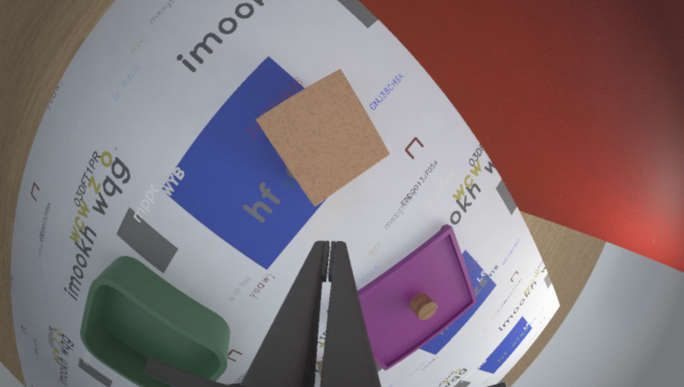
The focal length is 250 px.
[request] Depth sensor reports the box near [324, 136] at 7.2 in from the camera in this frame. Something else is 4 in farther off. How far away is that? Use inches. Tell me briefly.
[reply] That would be 11.2 in.
